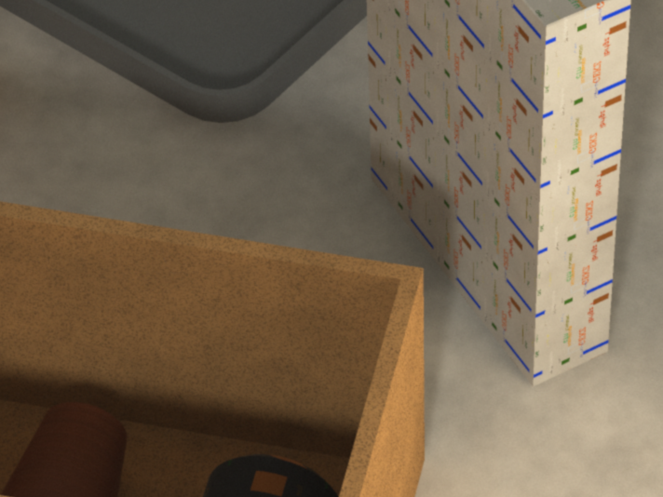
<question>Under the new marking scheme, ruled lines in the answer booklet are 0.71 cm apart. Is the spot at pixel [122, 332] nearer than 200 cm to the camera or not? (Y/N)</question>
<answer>Y</answer>
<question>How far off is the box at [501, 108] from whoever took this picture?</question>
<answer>~168 cm</answer>
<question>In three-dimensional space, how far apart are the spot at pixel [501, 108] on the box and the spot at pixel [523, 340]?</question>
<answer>~17 cm</answer>
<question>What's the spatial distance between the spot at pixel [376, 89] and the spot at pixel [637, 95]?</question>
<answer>~20 cm</answer>
